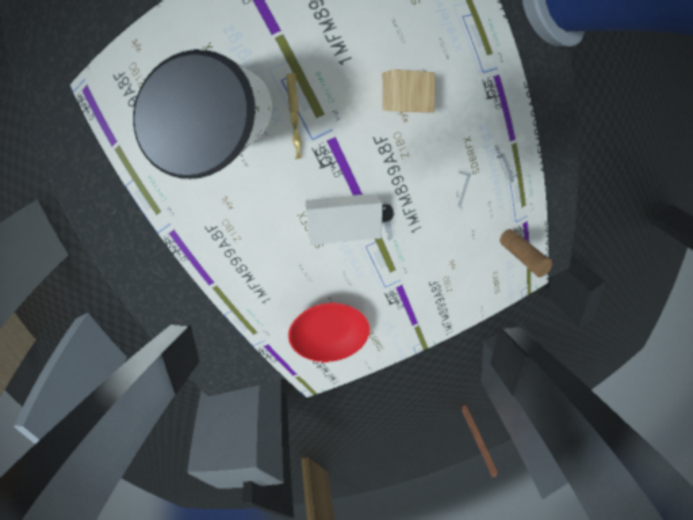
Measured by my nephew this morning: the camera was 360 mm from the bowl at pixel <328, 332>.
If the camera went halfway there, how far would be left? 180 mm
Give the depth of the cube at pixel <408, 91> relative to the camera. roughly 205 mm
